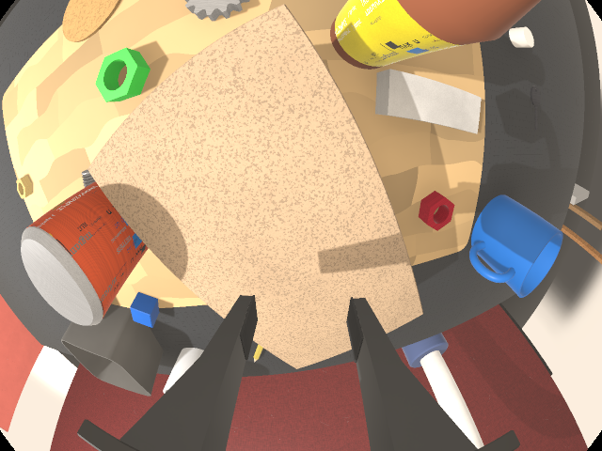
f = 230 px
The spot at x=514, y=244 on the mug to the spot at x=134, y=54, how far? 15.1 inches
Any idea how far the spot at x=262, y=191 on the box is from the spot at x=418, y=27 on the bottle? 3.8 inches
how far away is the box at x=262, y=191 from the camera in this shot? 3.8 inches
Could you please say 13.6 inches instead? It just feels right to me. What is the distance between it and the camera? 3.8 inches
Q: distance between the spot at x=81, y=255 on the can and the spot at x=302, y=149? 4.4 inches
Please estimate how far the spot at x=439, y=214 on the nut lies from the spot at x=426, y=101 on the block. 4.6 inches
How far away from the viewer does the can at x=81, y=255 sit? 2.6 inches
